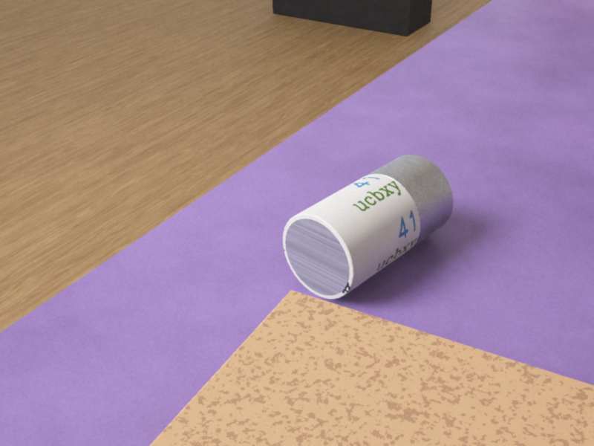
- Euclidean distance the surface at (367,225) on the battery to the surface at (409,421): 73 mm
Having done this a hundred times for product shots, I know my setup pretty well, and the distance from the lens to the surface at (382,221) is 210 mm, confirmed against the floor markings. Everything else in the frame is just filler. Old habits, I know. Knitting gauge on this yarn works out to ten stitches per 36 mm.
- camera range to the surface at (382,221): 210 mm
